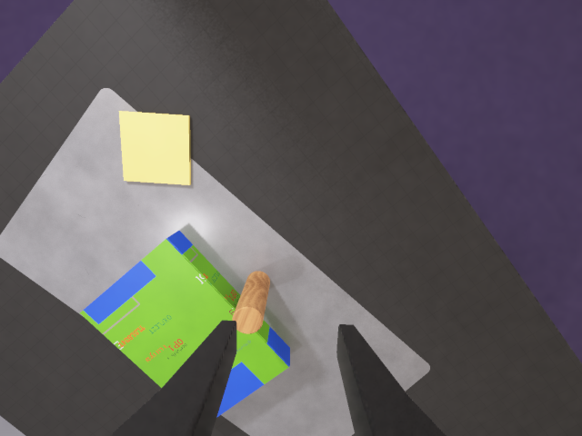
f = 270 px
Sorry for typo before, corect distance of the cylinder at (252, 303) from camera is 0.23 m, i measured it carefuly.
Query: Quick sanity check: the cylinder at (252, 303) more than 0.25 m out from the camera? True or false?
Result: False
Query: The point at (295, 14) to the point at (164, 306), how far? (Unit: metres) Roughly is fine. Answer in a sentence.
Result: It comes to 0.3 m.
